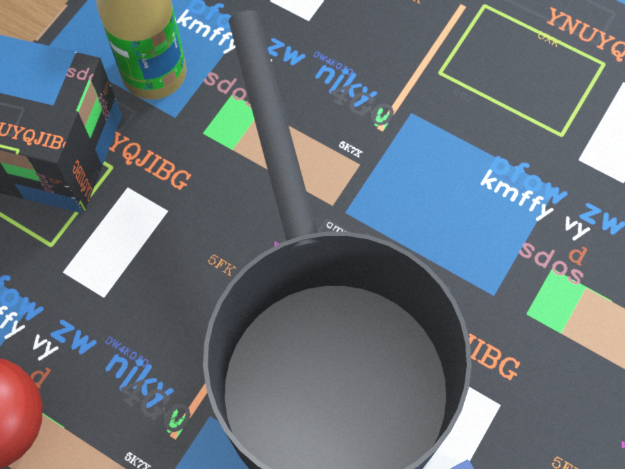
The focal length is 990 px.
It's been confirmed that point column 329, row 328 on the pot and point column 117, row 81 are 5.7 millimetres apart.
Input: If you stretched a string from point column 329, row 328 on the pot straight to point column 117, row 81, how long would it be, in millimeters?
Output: It looks closer to 276 millimetres, so I'd double-check that 5.7 millimetres.
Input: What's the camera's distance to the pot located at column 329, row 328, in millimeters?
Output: 730 millimetres
